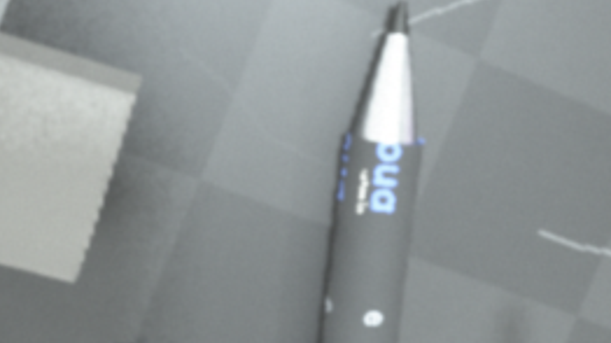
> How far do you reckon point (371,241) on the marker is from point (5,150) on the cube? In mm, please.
80 mm.
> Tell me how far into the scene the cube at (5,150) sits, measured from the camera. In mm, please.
193 mm.
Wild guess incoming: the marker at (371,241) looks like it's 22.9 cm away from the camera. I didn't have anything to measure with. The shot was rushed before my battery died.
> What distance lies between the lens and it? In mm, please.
226 mm.
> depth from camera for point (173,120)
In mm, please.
234 mm.
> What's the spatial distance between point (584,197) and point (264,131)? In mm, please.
82 mm.
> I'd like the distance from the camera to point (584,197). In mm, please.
249 mm.
